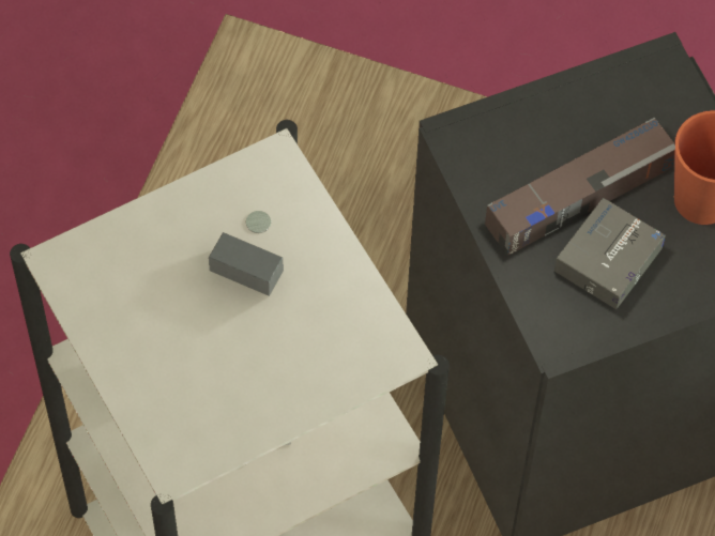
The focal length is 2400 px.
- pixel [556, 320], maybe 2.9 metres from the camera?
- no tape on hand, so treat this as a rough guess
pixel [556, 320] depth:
2.35 metres
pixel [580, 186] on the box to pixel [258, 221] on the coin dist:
0.35 metres
